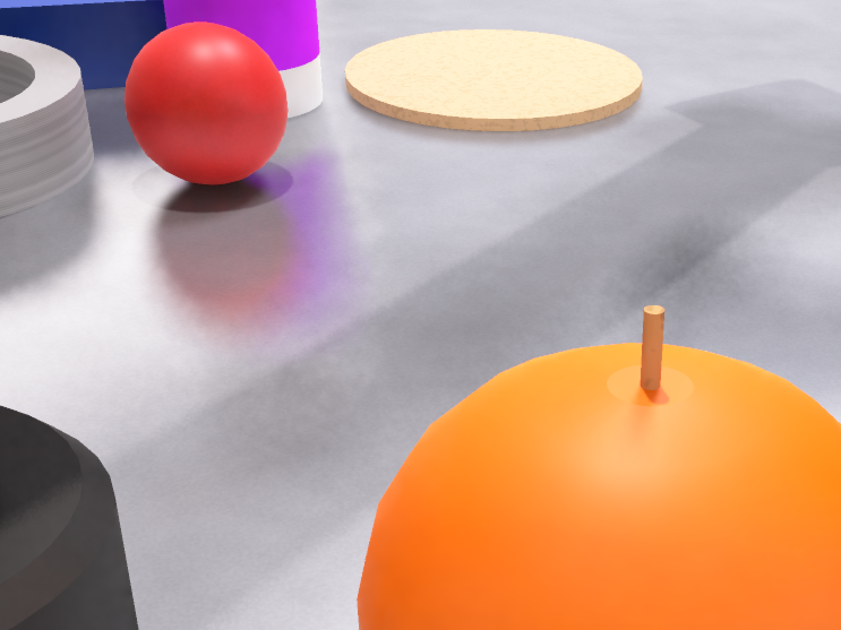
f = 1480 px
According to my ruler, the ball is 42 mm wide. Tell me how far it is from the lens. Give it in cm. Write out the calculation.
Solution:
True size ≈ 4.2 cm (your figure)
Opposite edges: (125, 103), (286, 103)
Apparent size = 286 − 125 = 161 px
Depth = focal length × true size / apparent size = 1480 × 4.2 / 161 = 38.6 cm
